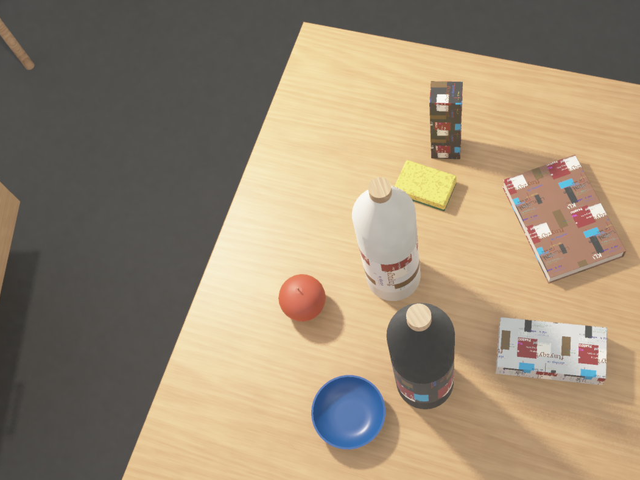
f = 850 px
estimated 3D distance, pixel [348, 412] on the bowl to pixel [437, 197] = 37.7 cm
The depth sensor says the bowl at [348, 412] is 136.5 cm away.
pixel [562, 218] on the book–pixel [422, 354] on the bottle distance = 45.3 cm
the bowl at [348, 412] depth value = 136.5 cm
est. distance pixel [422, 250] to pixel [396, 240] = 26.1 cm
